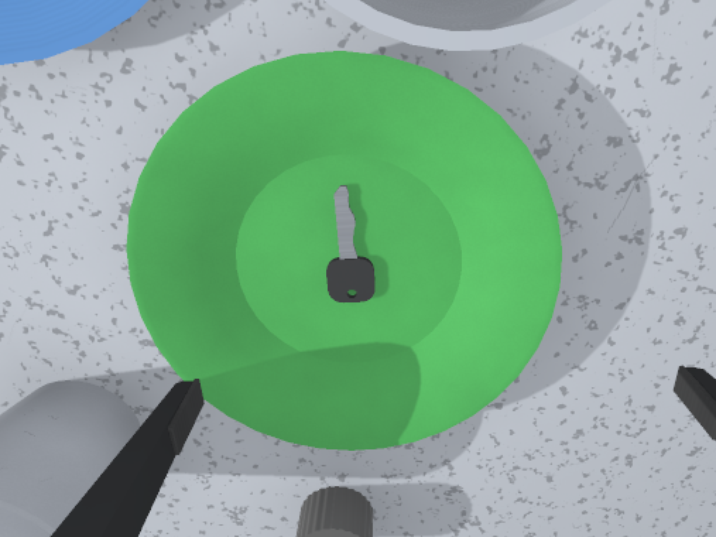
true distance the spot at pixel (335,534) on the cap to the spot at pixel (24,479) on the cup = 0.13 metres
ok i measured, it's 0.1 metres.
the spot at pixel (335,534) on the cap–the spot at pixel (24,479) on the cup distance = 0.1 metres
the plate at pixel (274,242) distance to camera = 0.16 metres
